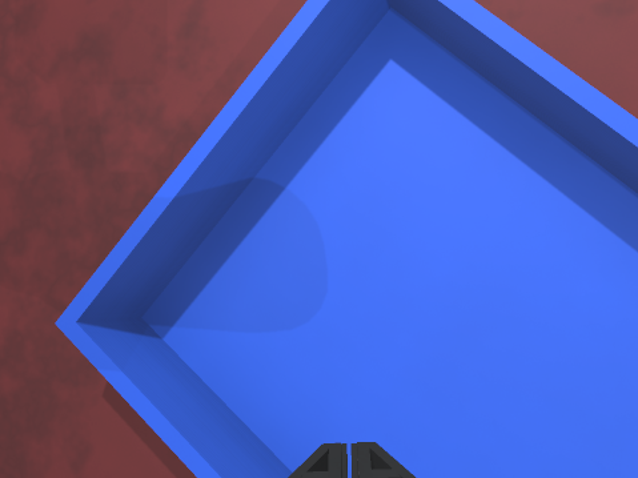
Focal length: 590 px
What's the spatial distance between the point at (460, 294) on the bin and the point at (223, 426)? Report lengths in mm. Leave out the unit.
124
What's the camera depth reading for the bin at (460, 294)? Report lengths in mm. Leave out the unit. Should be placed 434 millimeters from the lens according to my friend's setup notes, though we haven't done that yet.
262
